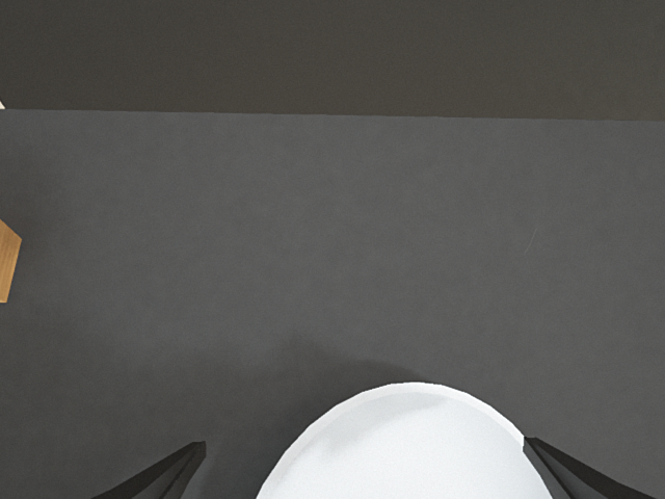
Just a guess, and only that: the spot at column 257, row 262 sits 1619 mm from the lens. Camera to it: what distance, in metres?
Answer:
0.158 metres
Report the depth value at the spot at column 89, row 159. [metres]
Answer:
0.158 metres
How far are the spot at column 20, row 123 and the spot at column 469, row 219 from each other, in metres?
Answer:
0.189 metres
